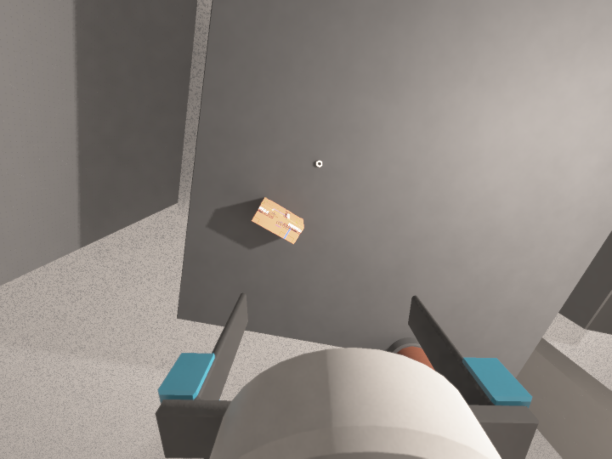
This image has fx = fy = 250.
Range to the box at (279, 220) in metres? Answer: 0.404
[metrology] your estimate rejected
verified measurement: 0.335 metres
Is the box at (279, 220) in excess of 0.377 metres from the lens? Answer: Nope.
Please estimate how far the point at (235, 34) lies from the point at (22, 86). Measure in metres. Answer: 0.353
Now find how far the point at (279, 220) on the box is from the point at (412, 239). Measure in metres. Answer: 0.218
